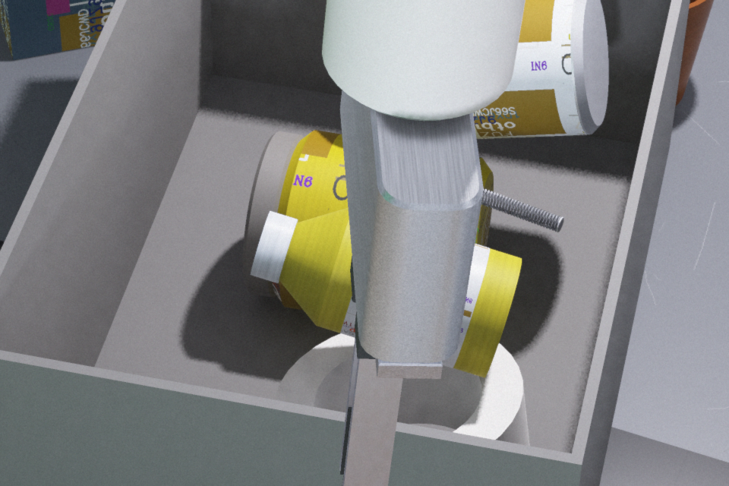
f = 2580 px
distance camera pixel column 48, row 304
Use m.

Relative to the camera, pixel column 48, row 304 sits at a depth of 1.171 m.

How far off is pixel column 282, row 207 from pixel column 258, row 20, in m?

In the real scene, pixel column 258, row 20 and pixel column 282, row 207 are separated by 0.183 m, point to point.

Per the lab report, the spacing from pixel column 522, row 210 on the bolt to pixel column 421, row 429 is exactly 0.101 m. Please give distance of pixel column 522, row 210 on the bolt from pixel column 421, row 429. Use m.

Taking depth into account, pixel column 522, row 210 on the bolt and pixel column 421, row 429 are 0.101 m apart.

